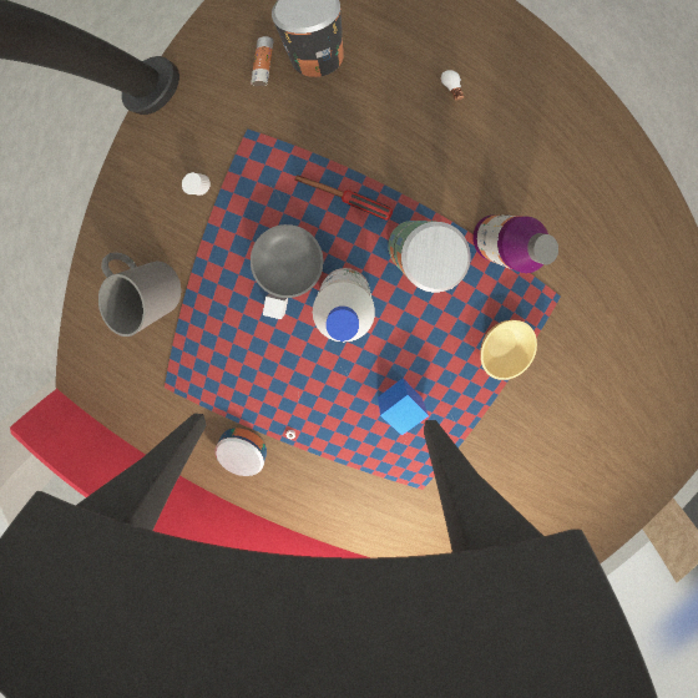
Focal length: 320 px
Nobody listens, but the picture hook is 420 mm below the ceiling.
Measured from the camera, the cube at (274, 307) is 395 mm away.
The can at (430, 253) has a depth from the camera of 274 mm.
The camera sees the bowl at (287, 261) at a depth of 393 mm.
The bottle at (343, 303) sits 300 mm from the camera.
